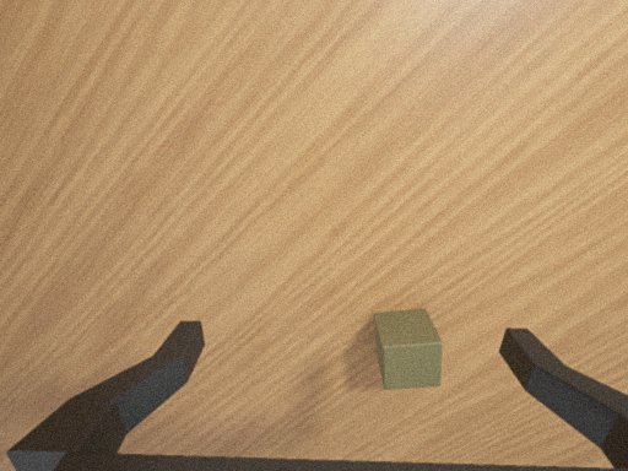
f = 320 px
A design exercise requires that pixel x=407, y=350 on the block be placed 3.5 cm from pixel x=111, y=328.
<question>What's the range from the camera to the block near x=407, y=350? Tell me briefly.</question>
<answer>Somewhere near 20.5 cm.</answer>
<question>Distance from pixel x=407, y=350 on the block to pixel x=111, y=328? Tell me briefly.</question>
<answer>Somewhere around 22.3 cm.</answer>
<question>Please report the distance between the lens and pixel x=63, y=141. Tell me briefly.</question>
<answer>Looks like 19.8 cm.</answer>
